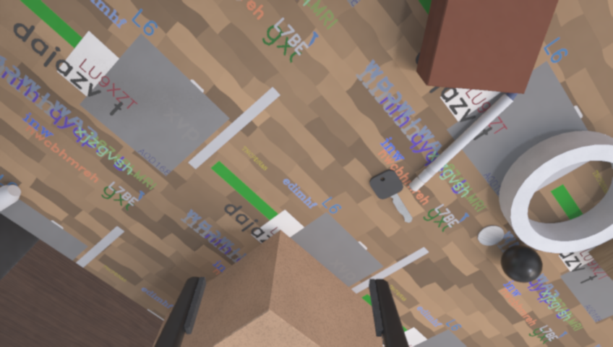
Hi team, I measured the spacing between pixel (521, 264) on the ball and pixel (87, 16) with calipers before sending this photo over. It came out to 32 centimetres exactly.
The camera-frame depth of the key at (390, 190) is 27 centimetres.
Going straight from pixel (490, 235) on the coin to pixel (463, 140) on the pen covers 9 centimetres.
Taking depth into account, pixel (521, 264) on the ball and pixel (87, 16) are 32 centimetres apart.
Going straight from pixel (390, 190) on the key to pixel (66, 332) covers 175 centimetres.
